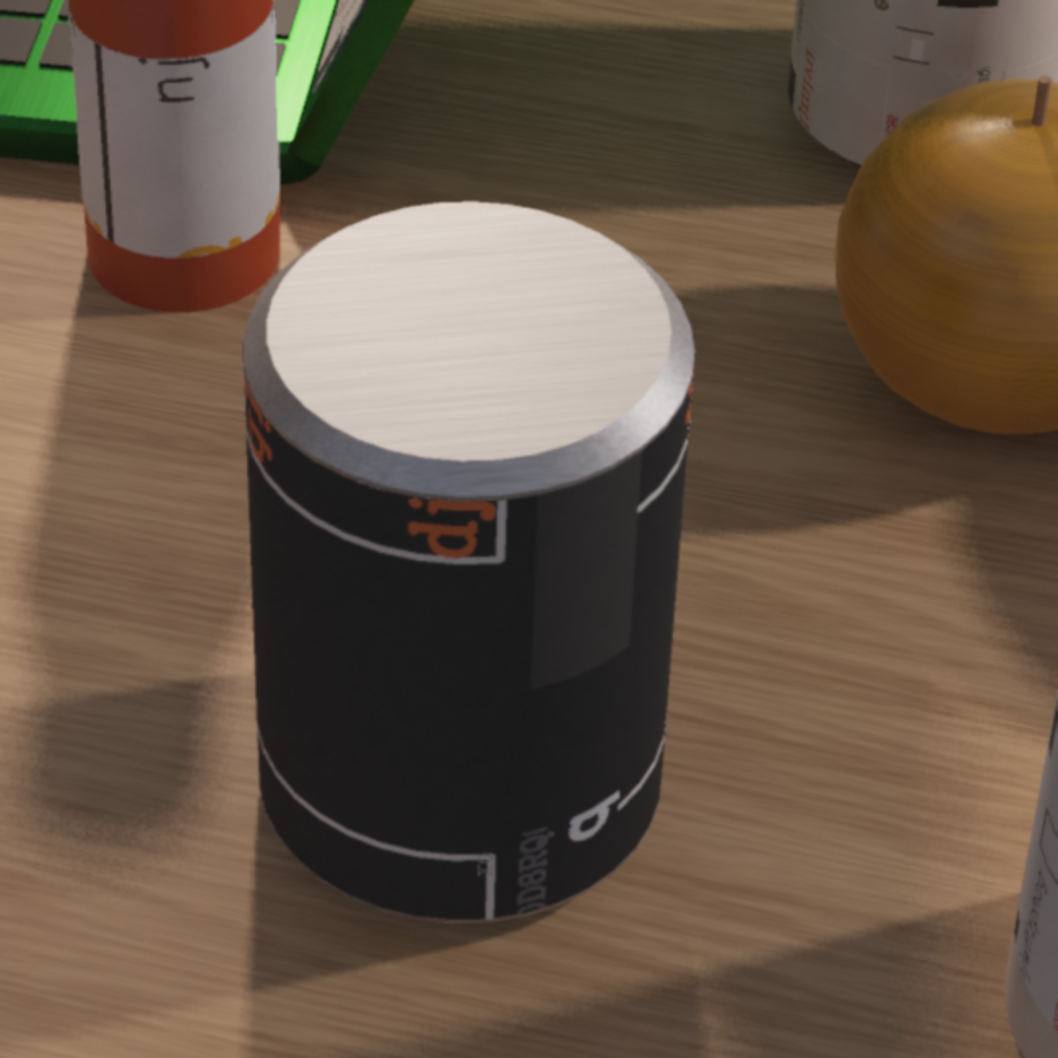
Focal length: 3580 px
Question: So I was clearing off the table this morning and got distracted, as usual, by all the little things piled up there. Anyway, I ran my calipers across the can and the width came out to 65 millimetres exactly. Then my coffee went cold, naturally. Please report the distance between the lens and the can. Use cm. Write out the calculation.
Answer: Physical span ≈ 6.5 cm (from the question)
Edge pixels: (251, 563), (678, 563)
Span in the image = 678 − 251 = 427 px
Depth = focal length × physical span ÷ span in the image = 3580 × 6.5 ÷ 427 = 54.5 cm
